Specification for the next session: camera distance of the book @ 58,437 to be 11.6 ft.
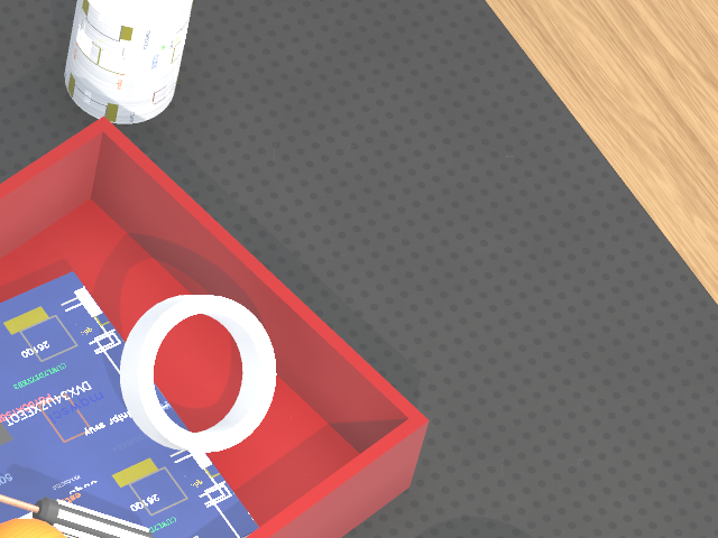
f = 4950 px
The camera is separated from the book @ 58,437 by 10.1 ft.
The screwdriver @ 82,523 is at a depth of 9.8 ft.
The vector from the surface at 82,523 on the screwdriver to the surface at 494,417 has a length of 1 ft.
